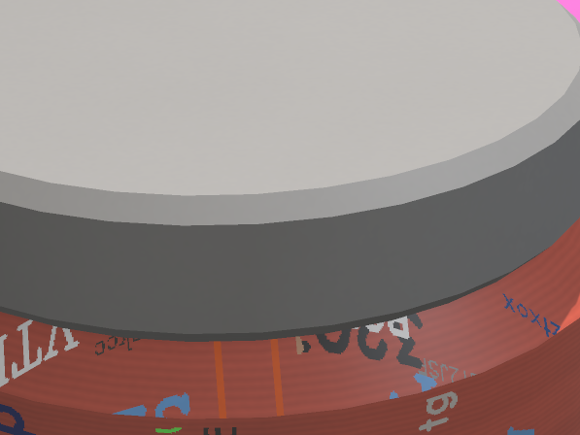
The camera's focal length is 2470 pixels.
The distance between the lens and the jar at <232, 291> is 223 mm.
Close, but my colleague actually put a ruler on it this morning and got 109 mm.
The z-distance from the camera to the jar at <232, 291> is 109 mm.
